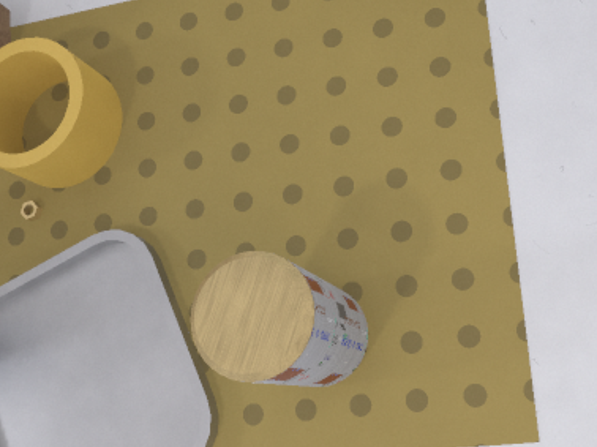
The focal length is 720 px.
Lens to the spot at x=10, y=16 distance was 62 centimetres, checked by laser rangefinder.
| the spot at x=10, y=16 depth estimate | 62 centimetres. |
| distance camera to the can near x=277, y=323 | 35 centimetres. |
